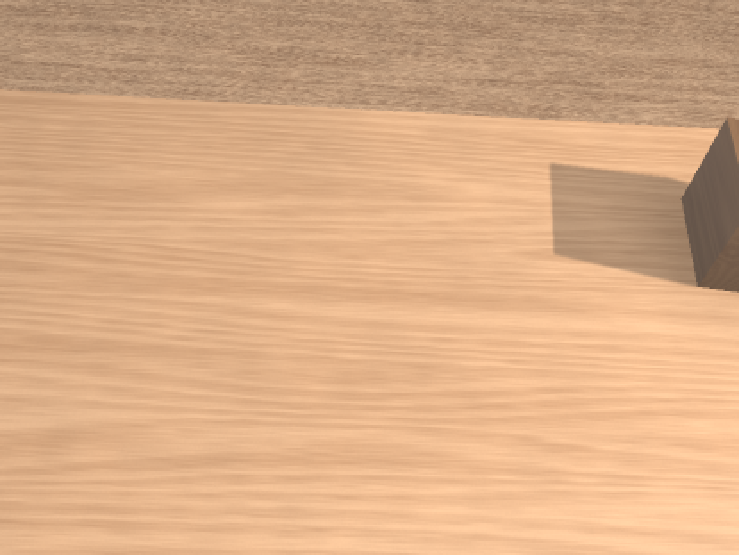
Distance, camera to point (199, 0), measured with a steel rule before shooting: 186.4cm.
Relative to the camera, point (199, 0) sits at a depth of 186.4cm.
